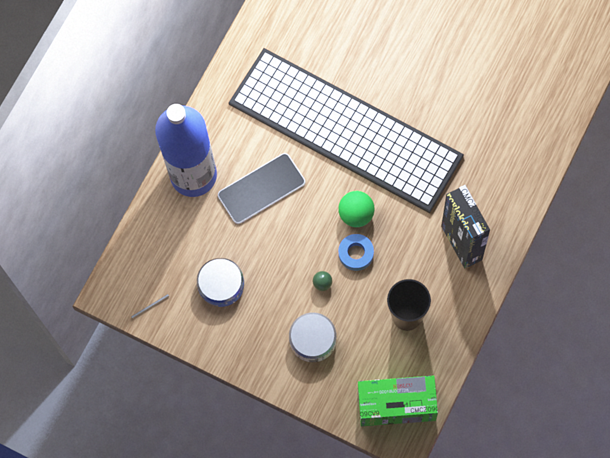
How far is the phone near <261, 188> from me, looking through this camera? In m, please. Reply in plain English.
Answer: The phone near <261, 188> has a depth from the camera of 3.02m.
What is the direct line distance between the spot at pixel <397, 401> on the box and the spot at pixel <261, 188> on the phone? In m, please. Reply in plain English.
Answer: Measured in 3D, the distance from the spot at pixel <397, 401> on the box to the spot at pixel <261, 188> on the phone is 0.48m.
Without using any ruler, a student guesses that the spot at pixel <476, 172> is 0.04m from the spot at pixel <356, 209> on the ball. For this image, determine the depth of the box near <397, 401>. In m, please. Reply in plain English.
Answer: The depth of the box near <397, 401> is 2.83m.
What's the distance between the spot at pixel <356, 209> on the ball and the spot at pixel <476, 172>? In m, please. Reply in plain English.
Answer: Taking depth into account, the spot at pixel <356, 209> on the ball and the spot at pixel <476, 172> are 0.25m apart.
